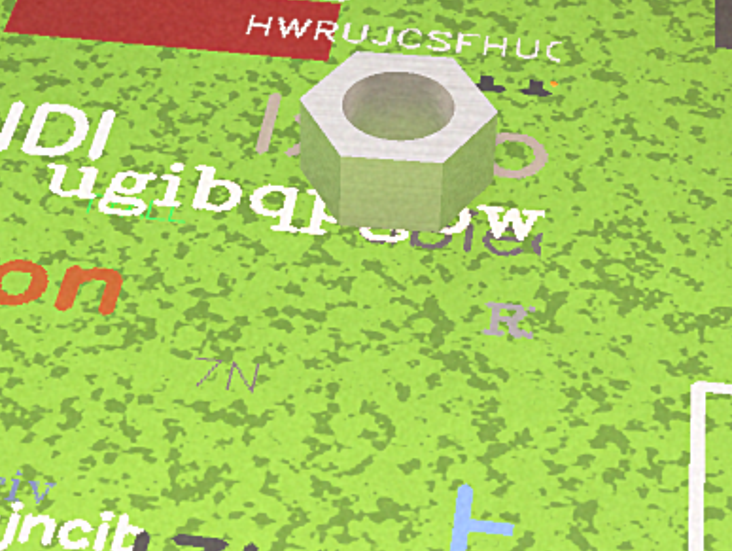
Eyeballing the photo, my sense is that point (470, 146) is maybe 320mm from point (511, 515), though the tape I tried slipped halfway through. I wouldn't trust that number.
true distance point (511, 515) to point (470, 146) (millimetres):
62
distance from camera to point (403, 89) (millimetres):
341
